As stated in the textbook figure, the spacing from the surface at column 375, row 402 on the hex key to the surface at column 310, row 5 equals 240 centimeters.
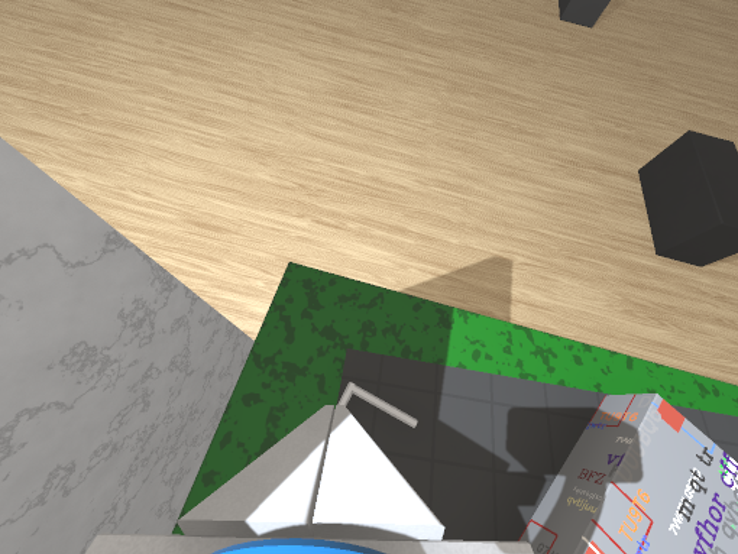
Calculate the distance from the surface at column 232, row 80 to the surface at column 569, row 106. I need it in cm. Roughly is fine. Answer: 181
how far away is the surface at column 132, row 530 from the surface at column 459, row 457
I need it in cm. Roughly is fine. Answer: 65
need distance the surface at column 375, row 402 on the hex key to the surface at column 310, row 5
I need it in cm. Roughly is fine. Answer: 240
